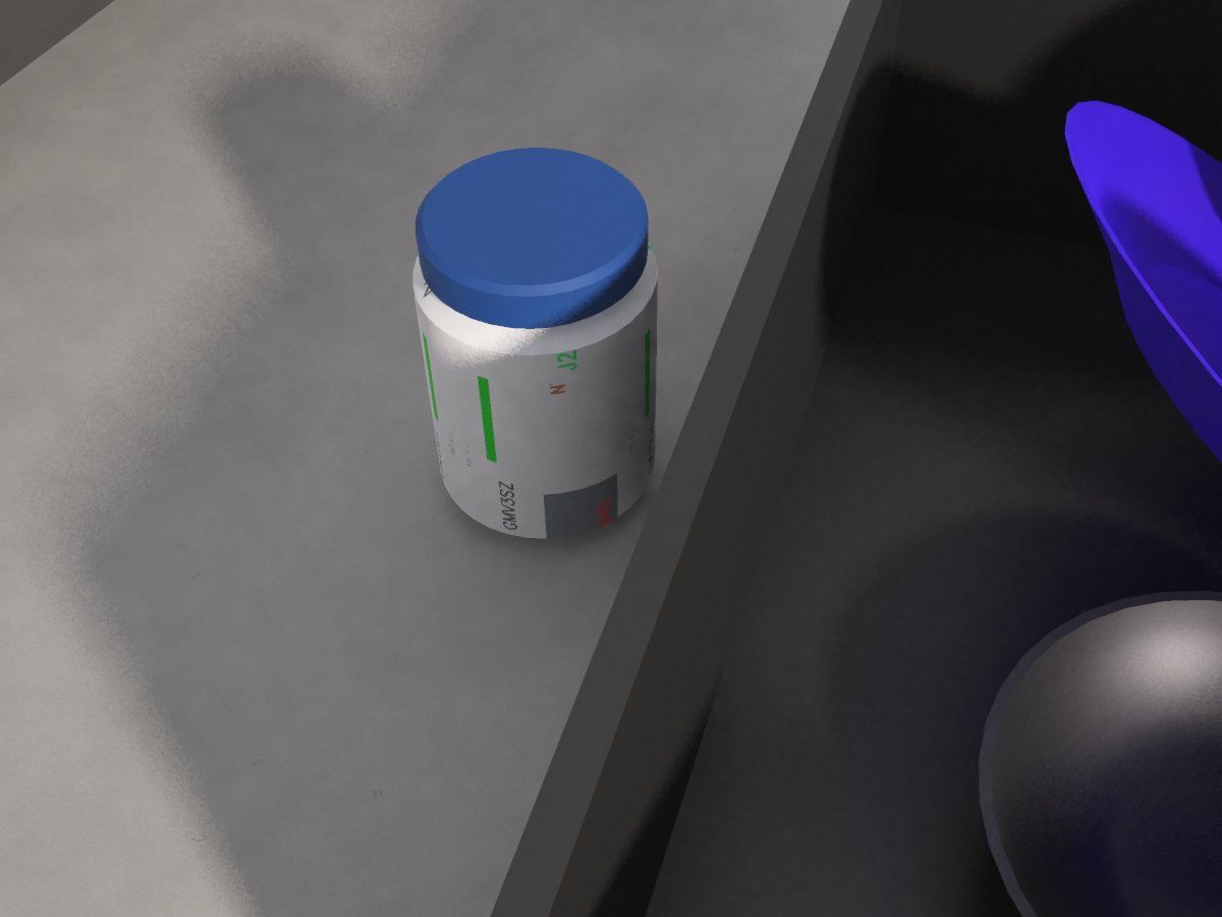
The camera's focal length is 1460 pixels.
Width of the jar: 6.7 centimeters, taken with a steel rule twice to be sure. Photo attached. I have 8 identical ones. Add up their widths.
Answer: 53.6 centimeters
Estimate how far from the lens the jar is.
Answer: 39.4 centimeters
